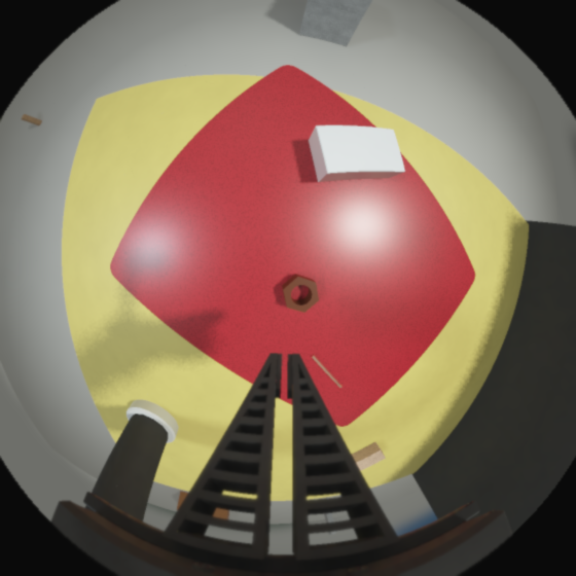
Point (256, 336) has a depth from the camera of 22.2 centimetres.
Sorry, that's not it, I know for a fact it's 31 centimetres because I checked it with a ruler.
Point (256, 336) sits 31 centimetres from the camera.
